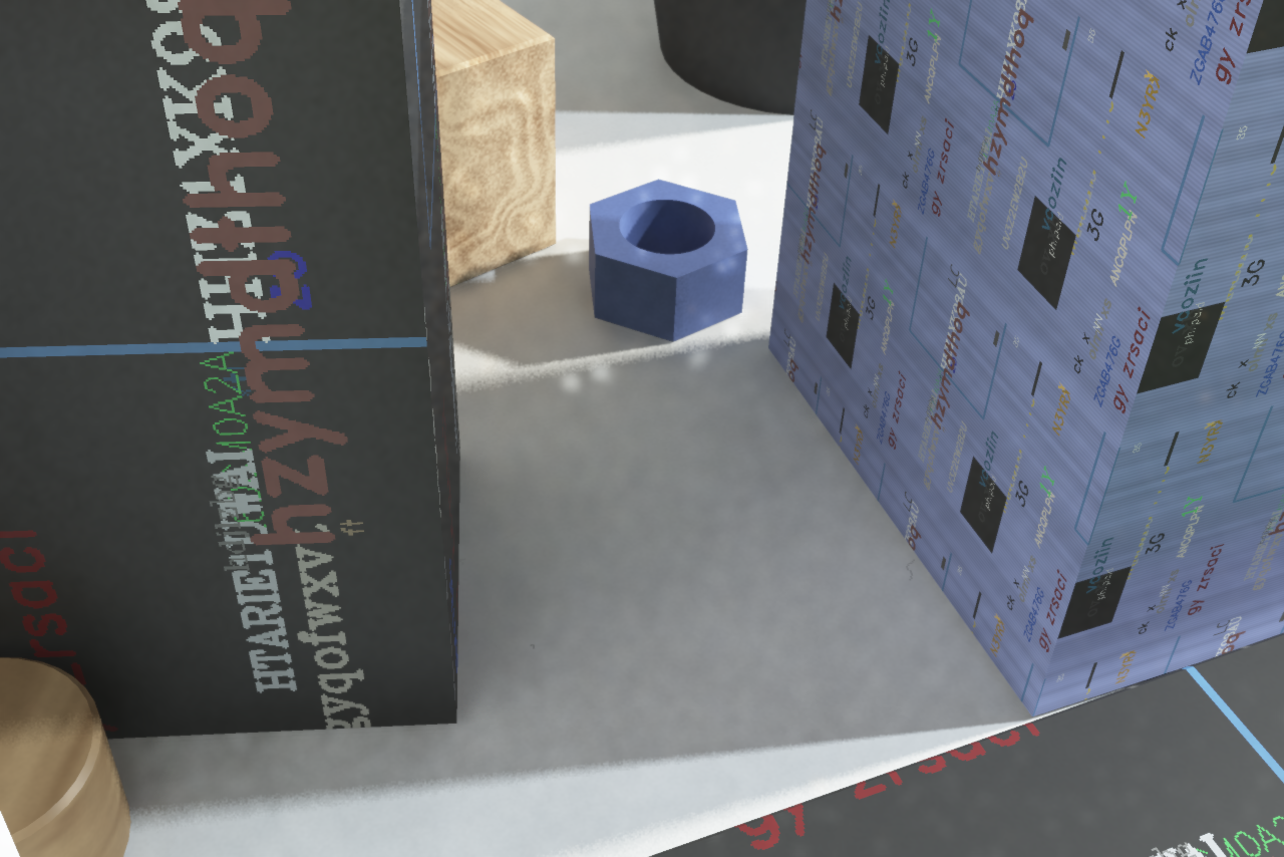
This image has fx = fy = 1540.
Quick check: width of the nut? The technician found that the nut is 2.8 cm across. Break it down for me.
Actual span = 2.8 cm, as given
No estimate is needed, so the answer is 2.8 cm.
